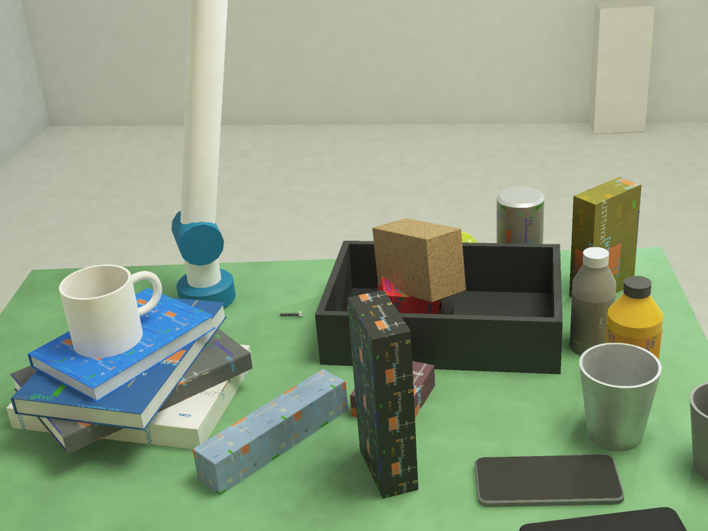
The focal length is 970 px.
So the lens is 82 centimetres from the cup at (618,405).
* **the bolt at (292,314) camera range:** 108.8 centimetres
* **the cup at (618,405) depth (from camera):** 82 centimetres
